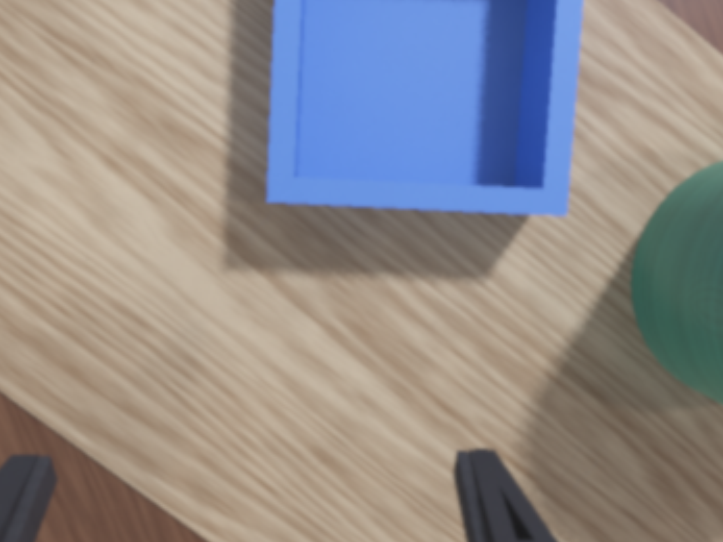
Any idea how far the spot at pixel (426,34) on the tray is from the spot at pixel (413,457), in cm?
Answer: 15.3 cm
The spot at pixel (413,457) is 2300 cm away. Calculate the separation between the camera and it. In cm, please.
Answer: About 26.5 cm, going by the photo. Is 2300 cm a typo?
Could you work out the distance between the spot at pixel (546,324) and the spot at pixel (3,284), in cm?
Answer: 19.8 cm
